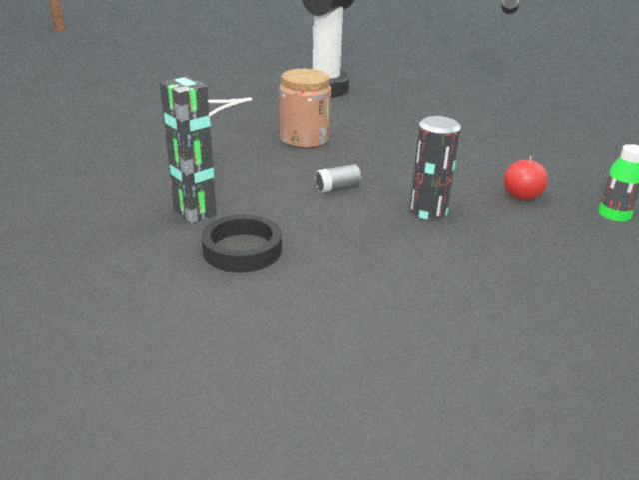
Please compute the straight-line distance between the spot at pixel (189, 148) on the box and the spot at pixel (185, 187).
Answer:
5.6cm
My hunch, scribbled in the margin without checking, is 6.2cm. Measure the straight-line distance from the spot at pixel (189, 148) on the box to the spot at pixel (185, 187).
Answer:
5.6cm
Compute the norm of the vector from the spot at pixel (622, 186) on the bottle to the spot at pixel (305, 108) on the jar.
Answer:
48.8cm
